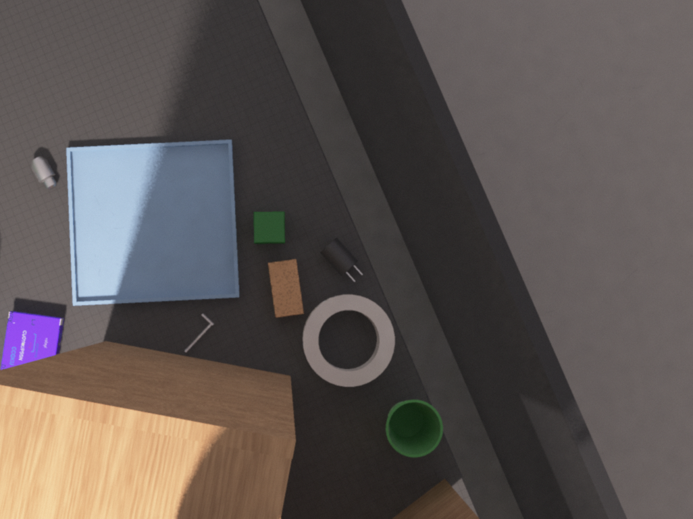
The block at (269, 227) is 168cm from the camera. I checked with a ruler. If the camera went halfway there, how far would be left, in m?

It works out to 0.84m.

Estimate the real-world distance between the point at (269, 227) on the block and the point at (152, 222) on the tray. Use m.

I get 0.15m.

